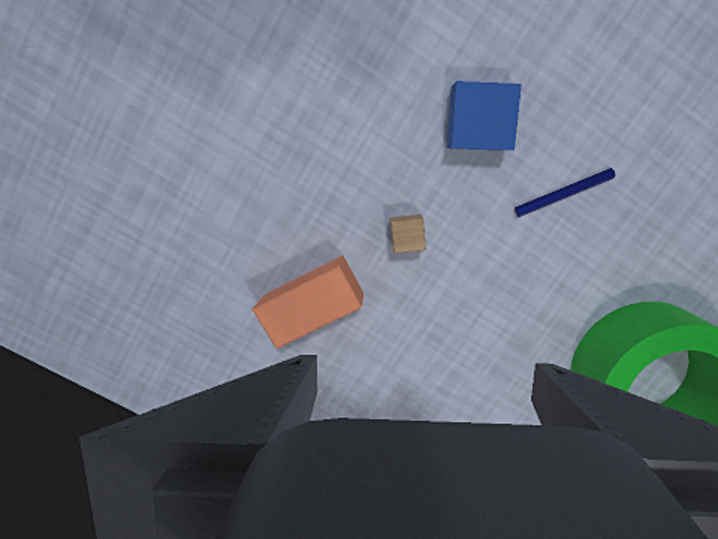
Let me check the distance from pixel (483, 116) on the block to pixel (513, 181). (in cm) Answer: roughly 5.6 cm
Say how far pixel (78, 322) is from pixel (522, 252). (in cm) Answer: roughly 33.8 cm
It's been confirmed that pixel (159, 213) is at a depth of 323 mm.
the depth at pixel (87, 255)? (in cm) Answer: roughly 33.4 cm
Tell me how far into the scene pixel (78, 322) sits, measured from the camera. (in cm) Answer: roughly 34.8 cm
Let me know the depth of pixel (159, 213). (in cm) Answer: 32.3 cm
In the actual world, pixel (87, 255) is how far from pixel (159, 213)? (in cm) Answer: roughly 6.4 cm
